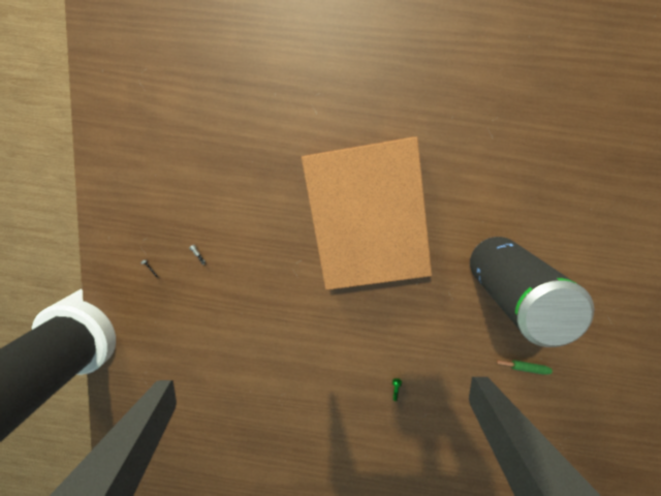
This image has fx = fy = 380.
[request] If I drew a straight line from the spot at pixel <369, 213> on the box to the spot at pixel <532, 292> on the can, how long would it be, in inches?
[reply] 6.2 inches.
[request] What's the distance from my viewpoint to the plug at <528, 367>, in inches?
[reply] 16.7 inches.
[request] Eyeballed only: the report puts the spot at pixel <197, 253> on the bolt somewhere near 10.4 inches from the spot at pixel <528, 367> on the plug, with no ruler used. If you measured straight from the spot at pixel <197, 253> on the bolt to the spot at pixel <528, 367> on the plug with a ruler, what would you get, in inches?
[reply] 15.2 inches.
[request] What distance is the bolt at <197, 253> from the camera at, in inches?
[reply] 16.4 inches.
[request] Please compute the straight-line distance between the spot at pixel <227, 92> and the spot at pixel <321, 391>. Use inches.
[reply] 13.7 inches.
